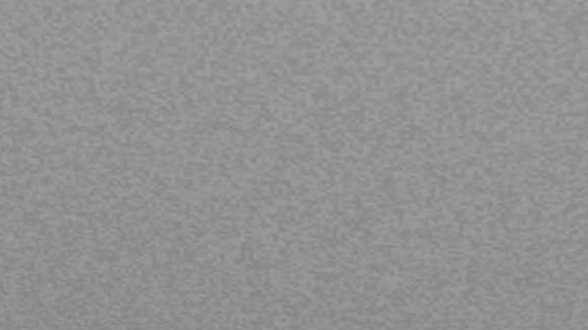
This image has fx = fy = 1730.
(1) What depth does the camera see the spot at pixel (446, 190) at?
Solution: 20.8 centimetres
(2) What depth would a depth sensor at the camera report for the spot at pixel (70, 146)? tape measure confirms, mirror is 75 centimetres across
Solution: 21 centimetres
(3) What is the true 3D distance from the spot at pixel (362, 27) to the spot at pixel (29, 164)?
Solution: 4.9 centimetres
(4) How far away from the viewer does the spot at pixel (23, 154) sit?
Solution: 21.2 centimetres
